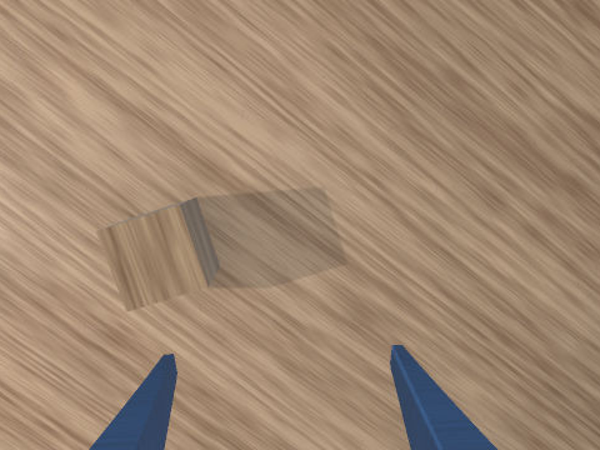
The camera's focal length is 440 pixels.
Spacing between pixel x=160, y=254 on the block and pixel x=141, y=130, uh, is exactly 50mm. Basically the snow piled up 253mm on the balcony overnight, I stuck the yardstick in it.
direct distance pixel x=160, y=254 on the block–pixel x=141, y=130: 50mm
